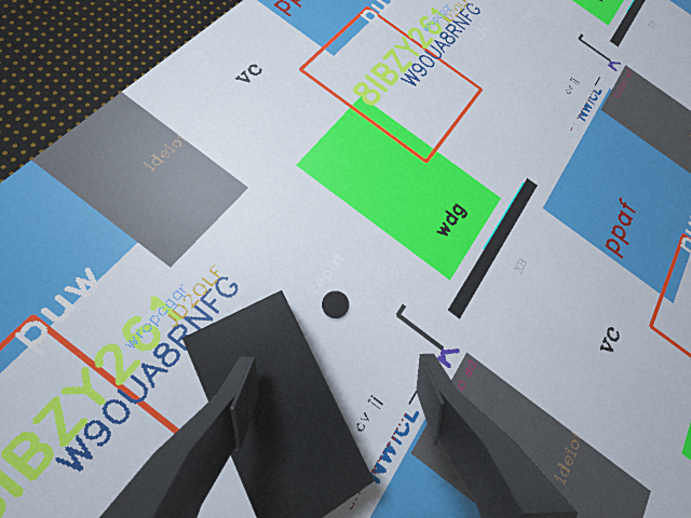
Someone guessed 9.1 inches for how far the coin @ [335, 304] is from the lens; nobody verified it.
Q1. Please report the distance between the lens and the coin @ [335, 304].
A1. Seen from the camera, the coin @ [335, 304] lies at a depth of 7.7 inches.

